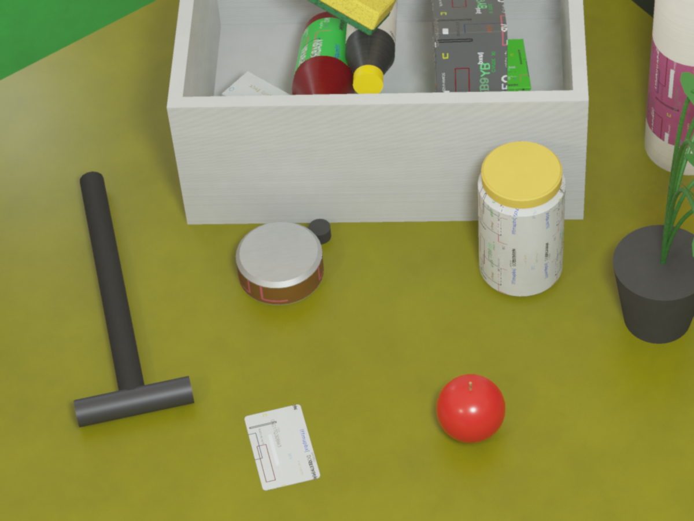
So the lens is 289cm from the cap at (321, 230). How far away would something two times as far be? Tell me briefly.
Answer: That comes to 578cm.
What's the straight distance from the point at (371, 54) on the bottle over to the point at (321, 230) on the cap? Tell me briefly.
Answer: Straight line: 25cm.
